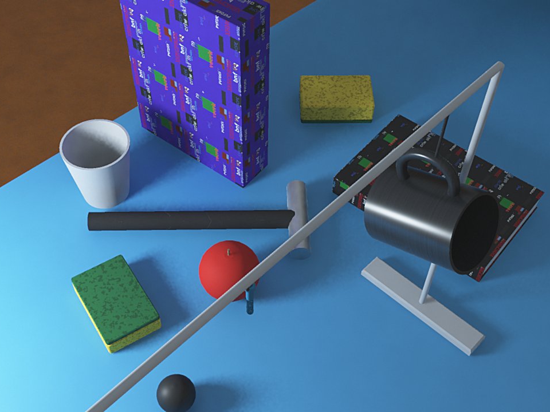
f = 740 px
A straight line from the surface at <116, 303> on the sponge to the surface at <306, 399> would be 246 mm long.
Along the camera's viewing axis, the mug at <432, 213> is 628 mm out.
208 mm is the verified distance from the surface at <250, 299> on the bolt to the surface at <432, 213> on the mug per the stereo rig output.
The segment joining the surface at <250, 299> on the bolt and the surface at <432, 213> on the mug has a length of 208 mm.
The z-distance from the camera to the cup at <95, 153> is 996 mm.
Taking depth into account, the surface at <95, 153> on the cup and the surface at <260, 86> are 251 mm apart.
